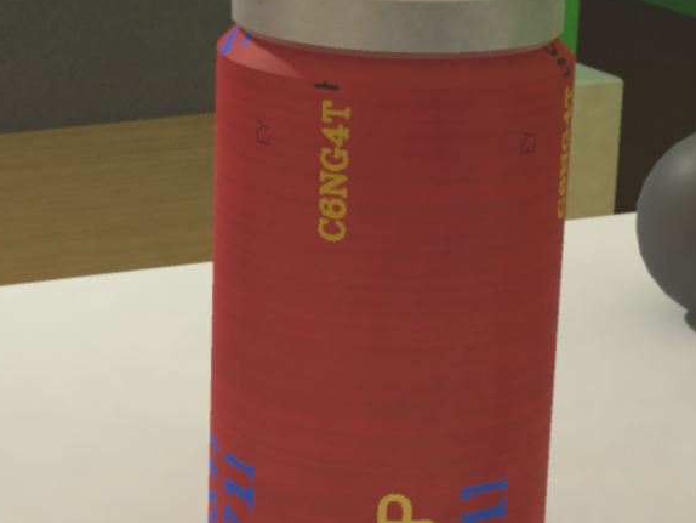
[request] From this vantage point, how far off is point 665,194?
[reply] 735 mm
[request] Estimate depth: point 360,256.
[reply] 482 mm
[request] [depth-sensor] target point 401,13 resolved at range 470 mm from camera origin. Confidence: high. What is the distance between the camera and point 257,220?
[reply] 493 mm
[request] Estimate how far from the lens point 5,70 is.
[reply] 4181 mm
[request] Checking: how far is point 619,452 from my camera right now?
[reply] 638 mm
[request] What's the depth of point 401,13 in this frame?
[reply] 470 mm
